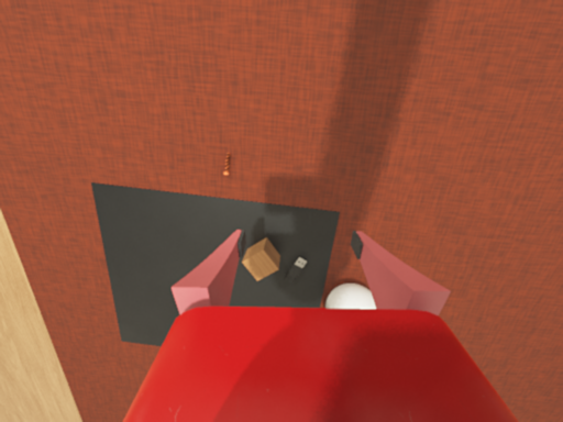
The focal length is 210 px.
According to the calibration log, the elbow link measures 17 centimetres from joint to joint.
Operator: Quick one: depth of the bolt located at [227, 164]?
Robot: 23.4 centimetres
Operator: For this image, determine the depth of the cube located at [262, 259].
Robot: 24 centimetres
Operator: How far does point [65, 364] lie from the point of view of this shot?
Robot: 36.6 centimetres
